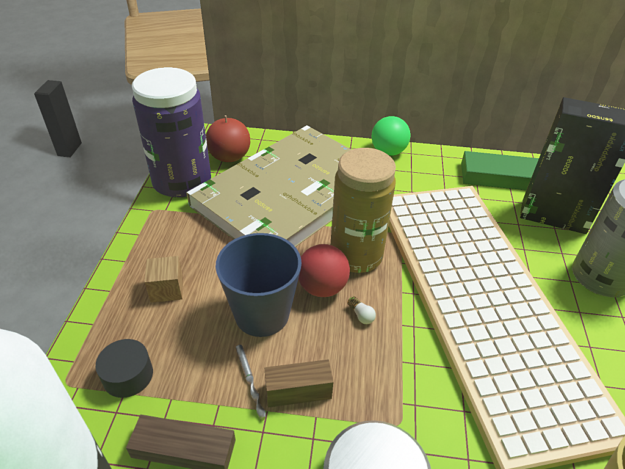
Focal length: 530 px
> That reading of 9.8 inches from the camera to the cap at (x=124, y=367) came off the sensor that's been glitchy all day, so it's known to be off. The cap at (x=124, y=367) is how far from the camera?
18.8 inches
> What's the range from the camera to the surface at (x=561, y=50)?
34.6 inches
